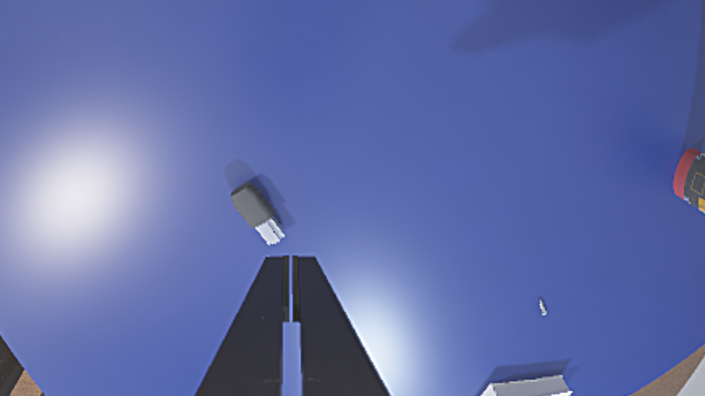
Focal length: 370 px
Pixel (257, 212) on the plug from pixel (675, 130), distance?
Around 0.37 m

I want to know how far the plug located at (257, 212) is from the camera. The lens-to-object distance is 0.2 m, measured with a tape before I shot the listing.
0.2 m

